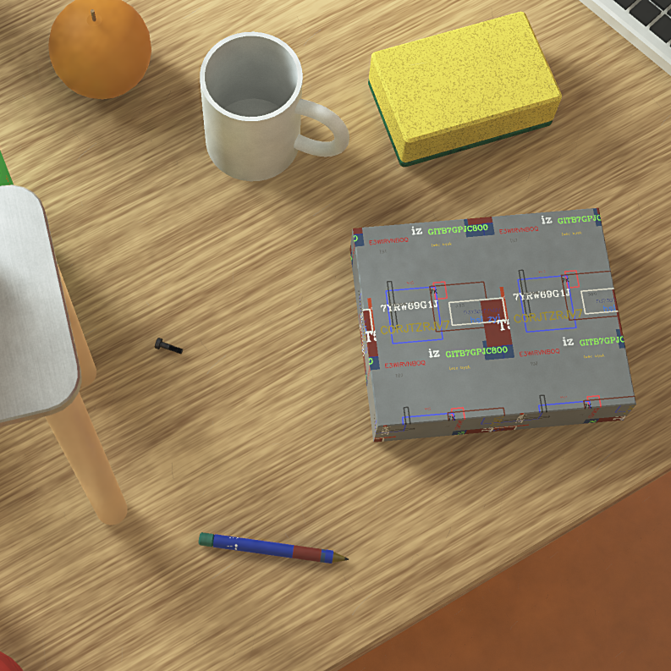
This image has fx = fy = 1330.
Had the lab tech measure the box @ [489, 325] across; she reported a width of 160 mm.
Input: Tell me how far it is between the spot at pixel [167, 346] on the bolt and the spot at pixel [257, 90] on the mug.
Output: roughly 190 mm
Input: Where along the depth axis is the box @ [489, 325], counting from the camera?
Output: roughly 823 mm
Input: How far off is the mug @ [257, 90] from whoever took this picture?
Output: roughly 899 mm
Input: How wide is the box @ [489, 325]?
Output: 160 mm
